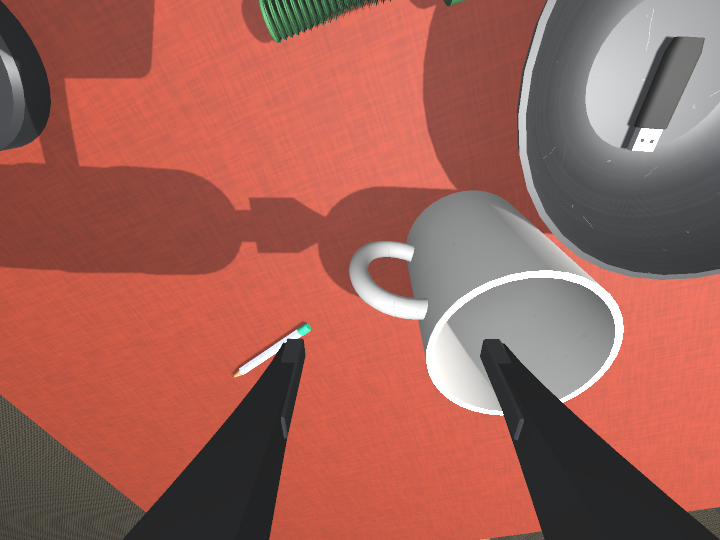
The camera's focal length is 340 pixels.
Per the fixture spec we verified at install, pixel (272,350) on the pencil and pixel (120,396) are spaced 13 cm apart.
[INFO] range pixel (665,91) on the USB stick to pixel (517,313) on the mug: 10.7 cm.
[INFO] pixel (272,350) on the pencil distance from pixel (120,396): 13 cm.
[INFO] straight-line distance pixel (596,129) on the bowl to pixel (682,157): 4.2 cm.
